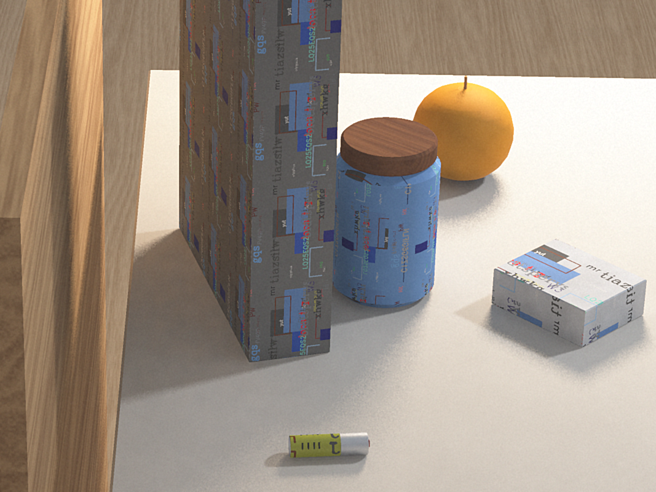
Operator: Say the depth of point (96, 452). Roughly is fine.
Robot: about 2.2 metres
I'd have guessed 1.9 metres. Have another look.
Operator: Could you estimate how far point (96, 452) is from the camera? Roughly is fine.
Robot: about 2.2 metres
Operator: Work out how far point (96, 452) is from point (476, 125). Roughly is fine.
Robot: about 0.5 metres
